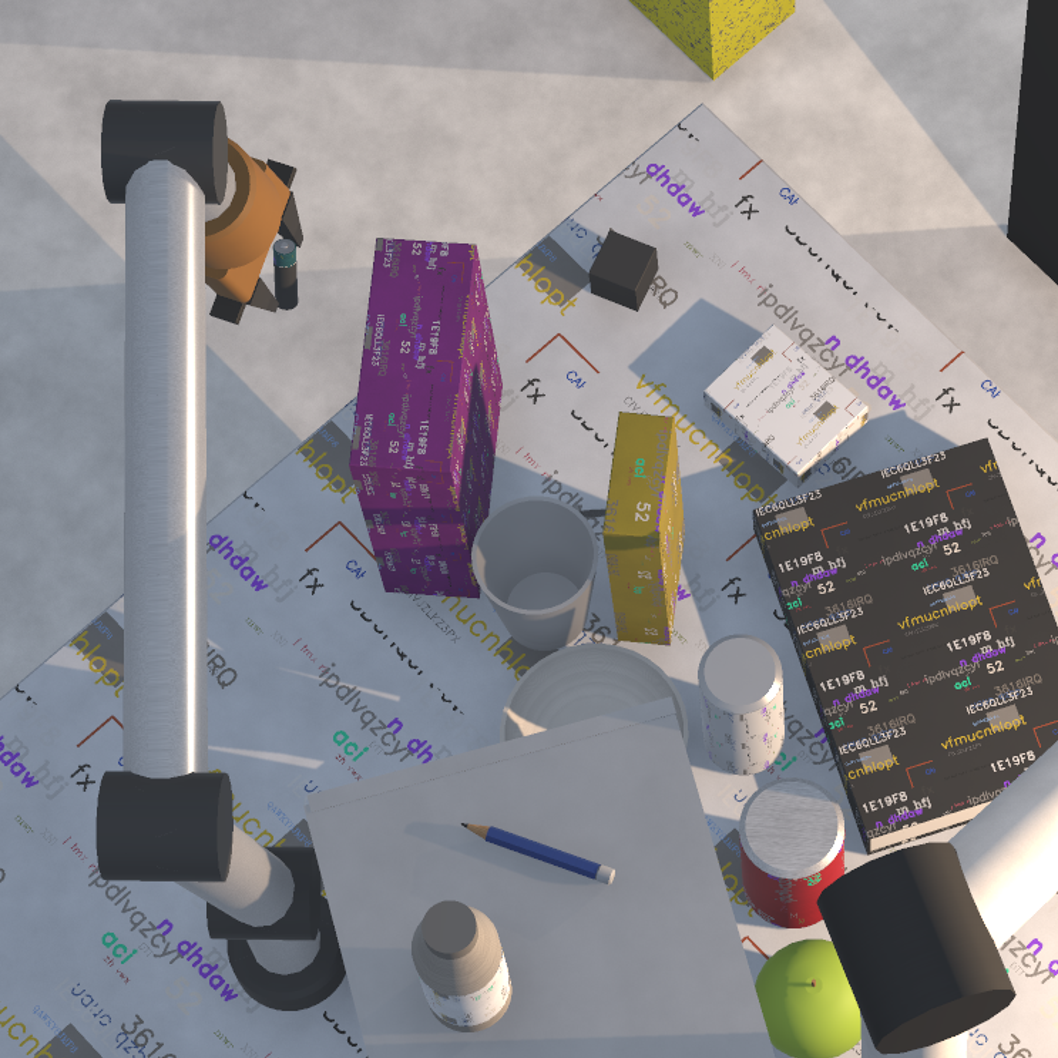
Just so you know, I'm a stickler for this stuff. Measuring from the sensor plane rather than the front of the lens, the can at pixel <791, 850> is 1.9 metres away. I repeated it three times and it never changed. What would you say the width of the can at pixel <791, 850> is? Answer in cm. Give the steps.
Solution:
Depth: about 190.0 cm (given)
Endpoints: (741, 852), (843, 852)
Apparent size = 843 - 741 = 102 px
Focal length: about 4240 px
Physical size = depth * apparent size / focal length = 190.0 * 102 / 4240 = 4.6 cm
